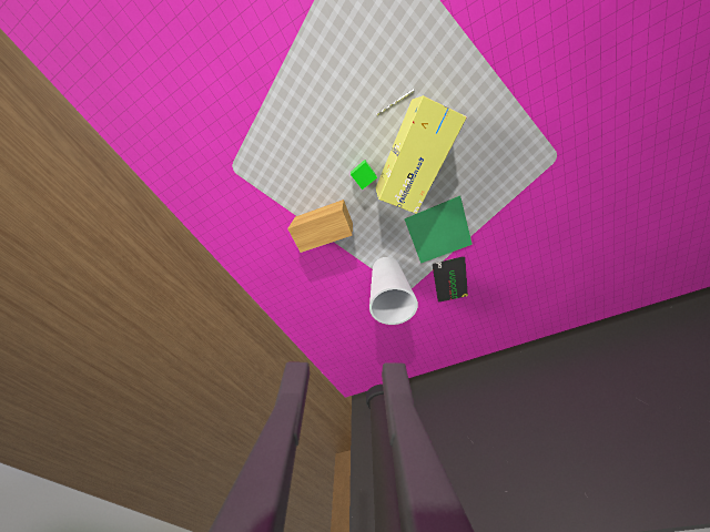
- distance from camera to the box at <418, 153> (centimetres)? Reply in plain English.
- It's roughly 27.2 centimeters from the lens.
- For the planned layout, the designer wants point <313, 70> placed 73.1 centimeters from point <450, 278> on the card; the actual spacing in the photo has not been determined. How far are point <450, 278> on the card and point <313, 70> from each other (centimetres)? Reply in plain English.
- Looks like 35.8 centimeters.
